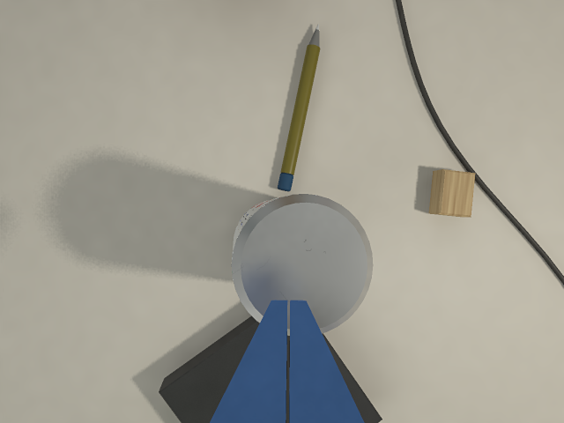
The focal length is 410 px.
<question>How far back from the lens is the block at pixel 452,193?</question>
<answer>30.1 centimeters</answer>
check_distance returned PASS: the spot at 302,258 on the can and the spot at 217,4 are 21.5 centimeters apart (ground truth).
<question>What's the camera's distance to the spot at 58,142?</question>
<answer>28.6 centimeters</answer>
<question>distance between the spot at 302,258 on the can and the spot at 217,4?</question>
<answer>21.5 centimeters</answer>
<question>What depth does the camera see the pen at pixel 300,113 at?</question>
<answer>29.5 centimeters</answer>
